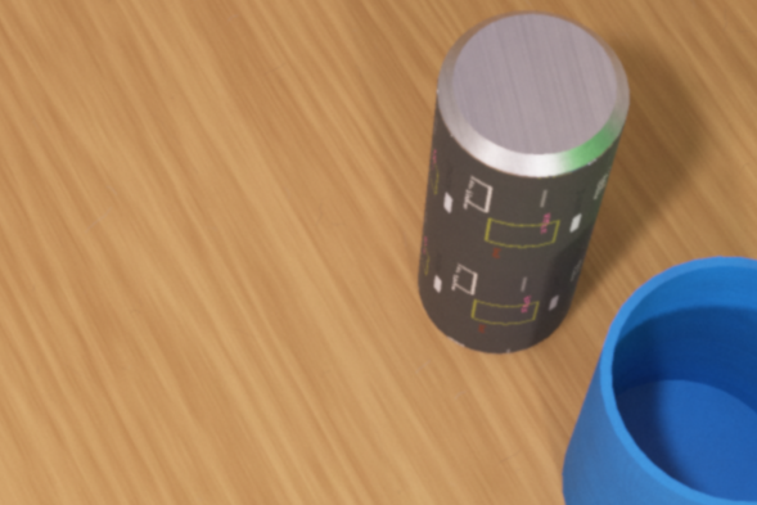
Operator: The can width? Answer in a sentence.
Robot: The span of the can from edge to edge is 5.1cm.
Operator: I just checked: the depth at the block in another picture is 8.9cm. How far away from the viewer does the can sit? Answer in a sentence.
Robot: The distance between the lens and the can is 48.8cm.
